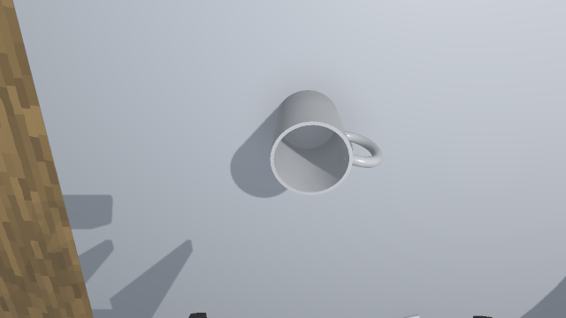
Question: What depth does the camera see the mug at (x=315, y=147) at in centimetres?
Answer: around 36.5 cm

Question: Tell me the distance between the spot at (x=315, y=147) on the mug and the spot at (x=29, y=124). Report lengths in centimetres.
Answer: around 146.1 cm

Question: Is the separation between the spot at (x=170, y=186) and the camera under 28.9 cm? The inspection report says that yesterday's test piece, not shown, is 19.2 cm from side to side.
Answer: no

